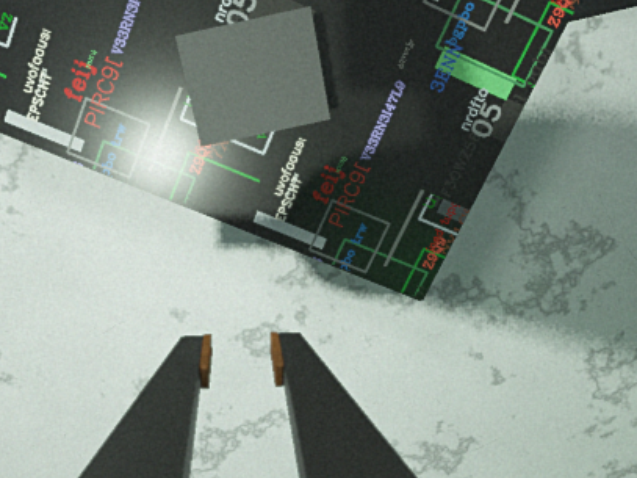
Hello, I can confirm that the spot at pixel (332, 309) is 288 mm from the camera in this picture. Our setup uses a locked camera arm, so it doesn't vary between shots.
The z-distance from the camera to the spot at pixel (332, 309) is 288 mm.
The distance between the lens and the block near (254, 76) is 151 mm.
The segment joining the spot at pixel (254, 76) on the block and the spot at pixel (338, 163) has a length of 77 mm.
